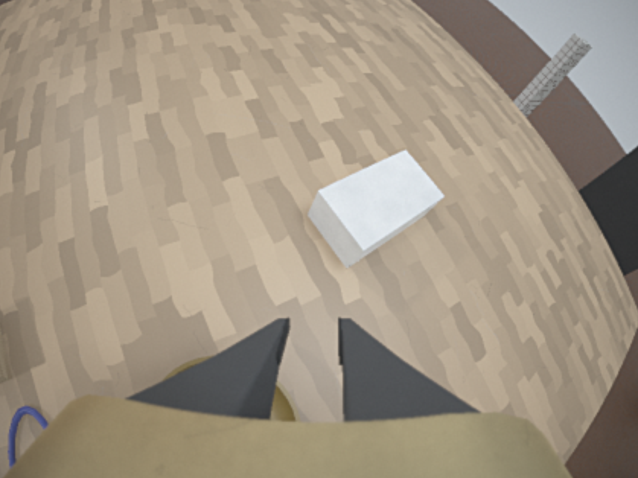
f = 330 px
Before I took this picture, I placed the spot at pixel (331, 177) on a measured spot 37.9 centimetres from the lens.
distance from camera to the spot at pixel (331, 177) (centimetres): 37.9
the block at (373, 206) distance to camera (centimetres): 31.6
